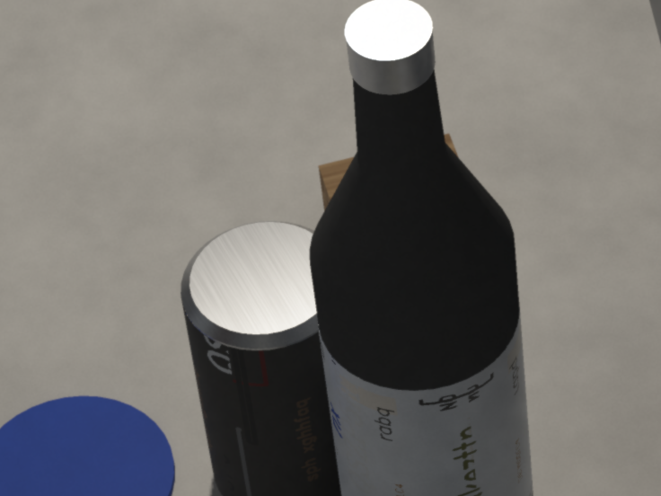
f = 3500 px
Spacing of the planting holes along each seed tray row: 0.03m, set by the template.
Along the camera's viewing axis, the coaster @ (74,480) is 1.46m out.
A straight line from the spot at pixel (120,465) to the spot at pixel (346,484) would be 0.14m long.
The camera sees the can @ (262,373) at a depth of 1.37m.
